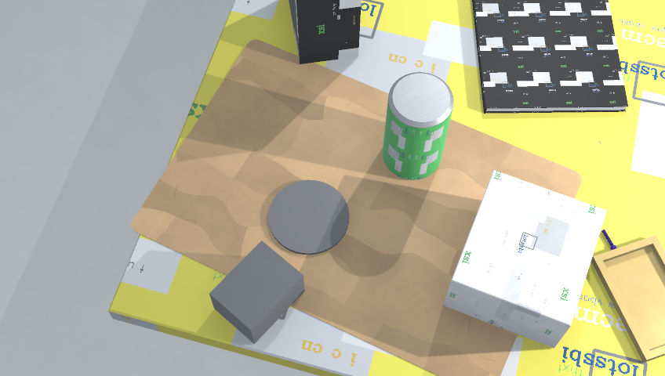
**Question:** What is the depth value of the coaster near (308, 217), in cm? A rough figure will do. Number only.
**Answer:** 100

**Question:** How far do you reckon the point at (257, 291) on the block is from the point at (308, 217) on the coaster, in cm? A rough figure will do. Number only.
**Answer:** 12

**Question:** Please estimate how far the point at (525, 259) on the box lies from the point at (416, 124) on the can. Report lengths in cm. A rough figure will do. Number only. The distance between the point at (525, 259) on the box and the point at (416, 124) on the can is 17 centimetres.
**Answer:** 17

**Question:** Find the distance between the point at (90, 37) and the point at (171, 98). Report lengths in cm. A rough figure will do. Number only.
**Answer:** 27

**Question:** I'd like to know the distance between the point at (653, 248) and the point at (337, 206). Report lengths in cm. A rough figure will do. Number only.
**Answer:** 34

